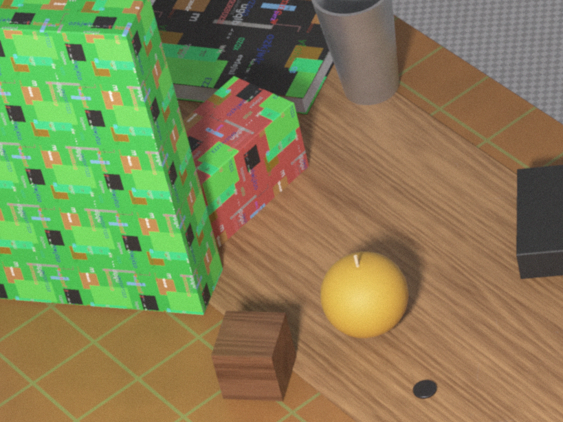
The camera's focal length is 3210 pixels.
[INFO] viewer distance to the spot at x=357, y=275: 8 feet
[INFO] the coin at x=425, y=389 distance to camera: 7.9 feet
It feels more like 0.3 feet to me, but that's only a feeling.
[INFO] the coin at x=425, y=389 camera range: 7.9 feet
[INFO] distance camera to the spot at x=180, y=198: 8.1 feet
